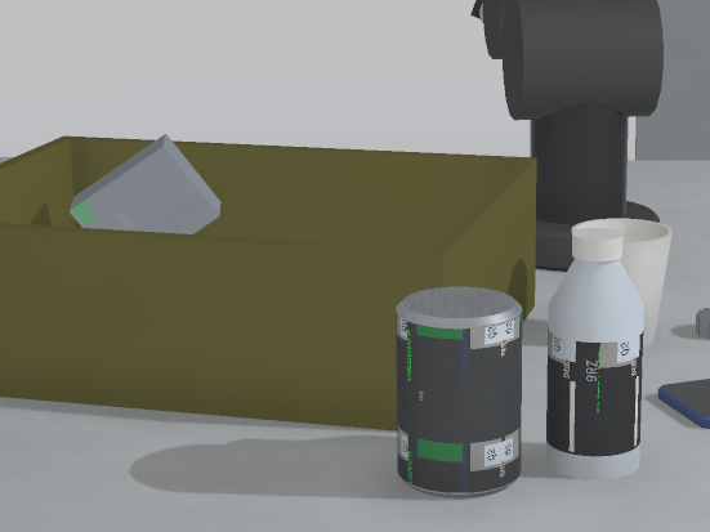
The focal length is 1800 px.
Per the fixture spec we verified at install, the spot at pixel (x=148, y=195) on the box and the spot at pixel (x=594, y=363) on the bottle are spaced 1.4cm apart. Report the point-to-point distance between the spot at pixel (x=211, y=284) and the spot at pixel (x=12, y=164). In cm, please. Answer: 30.1cm
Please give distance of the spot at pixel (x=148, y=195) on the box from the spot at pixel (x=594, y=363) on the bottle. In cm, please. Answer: That 1.4cm doesn't fit this picture. I'd estimate 47.4cm.
